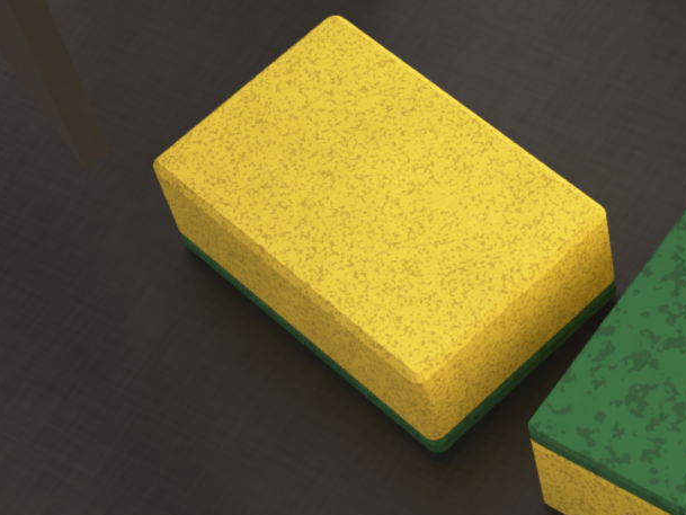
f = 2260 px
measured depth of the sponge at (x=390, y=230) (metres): 0.608
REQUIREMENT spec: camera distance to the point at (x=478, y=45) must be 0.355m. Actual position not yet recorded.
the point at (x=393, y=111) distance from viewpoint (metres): 0.631
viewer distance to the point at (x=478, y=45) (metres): 0.69
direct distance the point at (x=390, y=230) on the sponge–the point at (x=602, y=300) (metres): 0.065
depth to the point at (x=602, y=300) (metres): 0.625
